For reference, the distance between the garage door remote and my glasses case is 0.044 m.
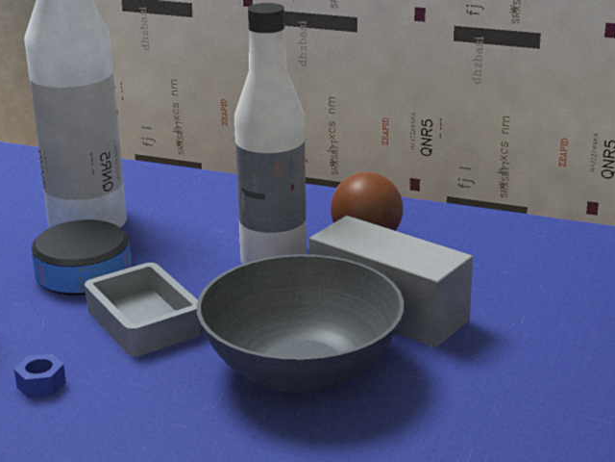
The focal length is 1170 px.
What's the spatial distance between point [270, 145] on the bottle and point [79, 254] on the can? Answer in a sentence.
Taking depth into account, point [270, 145] on the bottle and point [79, 254] on the can are 0.188 m apart.
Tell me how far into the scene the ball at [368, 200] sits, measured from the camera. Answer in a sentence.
The range from the camera to the ball at [368, 200] is 1.041 m.
